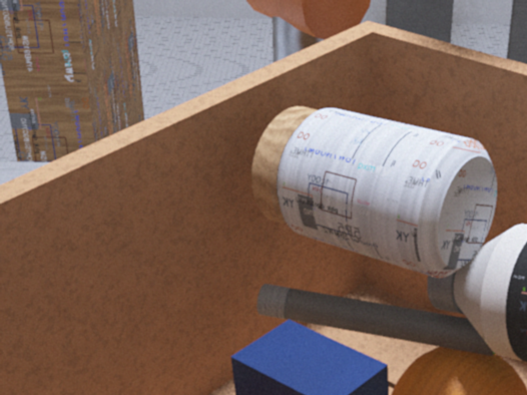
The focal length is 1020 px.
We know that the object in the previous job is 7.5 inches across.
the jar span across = 2 inches
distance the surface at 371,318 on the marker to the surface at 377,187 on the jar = 3 inches
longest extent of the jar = 4 inches
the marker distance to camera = 19 inches
